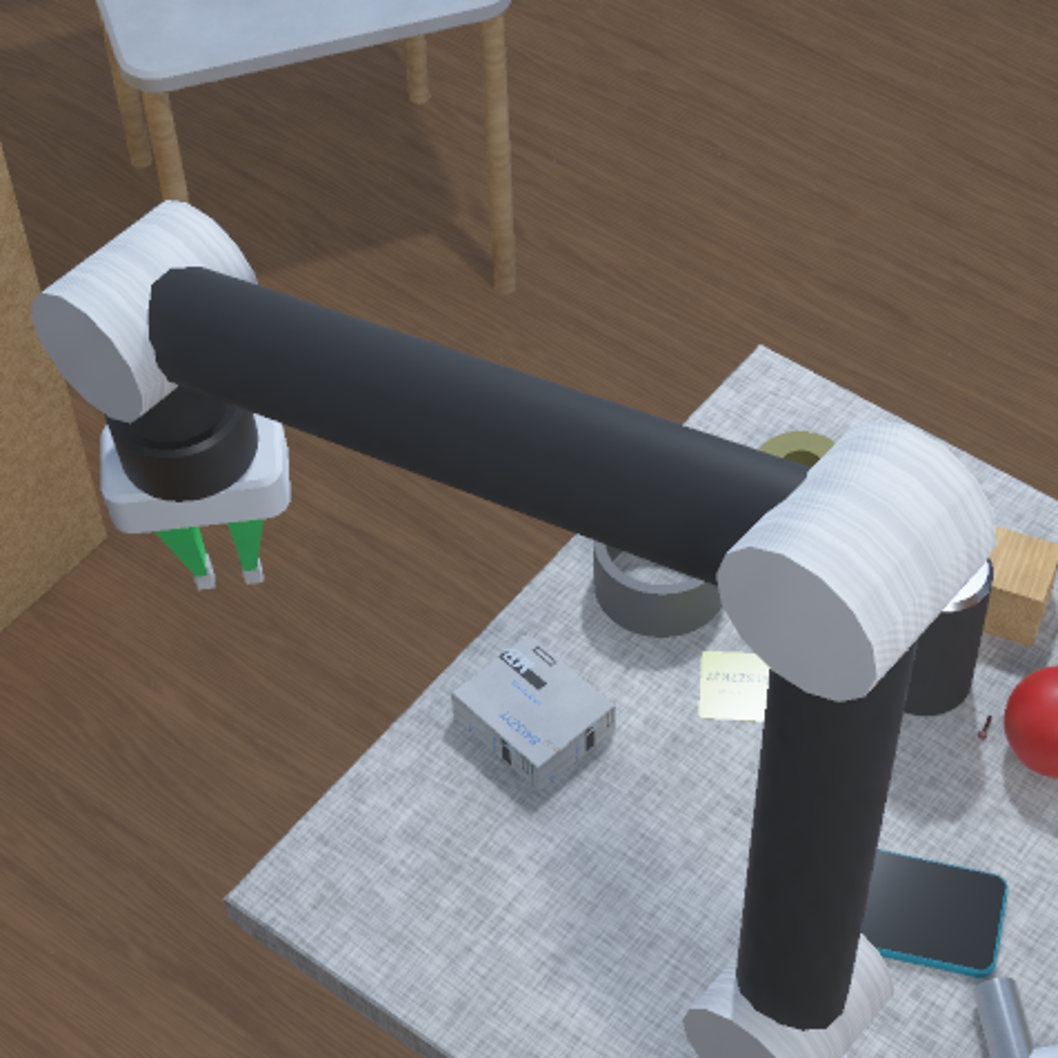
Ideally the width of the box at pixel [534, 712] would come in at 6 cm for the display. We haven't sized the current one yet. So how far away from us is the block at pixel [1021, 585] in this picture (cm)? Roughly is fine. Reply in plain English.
The block at pixel [1021, 585] sits 153 cm from the camera.
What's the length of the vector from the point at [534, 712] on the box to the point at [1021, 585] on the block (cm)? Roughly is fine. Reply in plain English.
A string stretched from the point at [534, 712] on the box to the point at [1021, 585] on the block would measure 33 cm.
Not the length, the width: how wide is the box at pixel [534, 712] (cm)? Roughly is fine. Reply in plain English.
The width across the box at pixel [534, 712] works out to 9 cm.
